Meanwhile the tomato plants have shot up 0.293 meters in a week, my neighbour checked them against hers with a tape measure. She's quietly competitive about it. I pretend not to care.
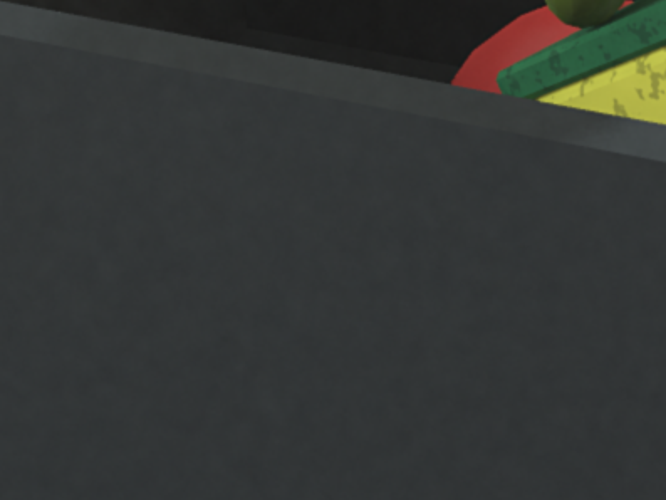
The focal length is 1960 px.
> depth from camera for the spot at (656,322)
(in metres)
0.228
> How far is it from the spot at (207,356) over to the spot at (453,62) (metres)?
0.207
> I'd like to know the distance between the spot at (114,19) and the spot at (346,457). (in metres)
0.151
